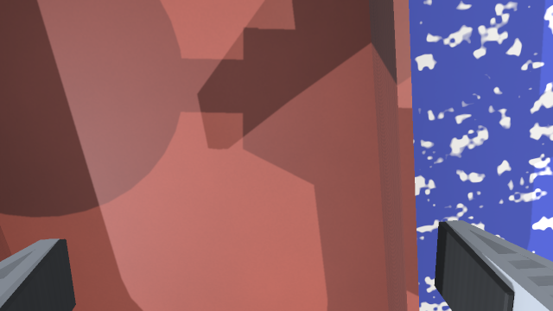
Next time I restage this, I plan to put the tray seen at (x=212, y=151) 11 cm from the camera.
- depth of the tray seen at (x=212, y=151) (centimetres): 14.9
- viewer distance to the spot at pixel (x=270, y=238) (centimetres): 15.9
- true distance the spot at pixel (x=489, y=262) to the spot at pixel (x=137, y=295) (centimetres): 11.9
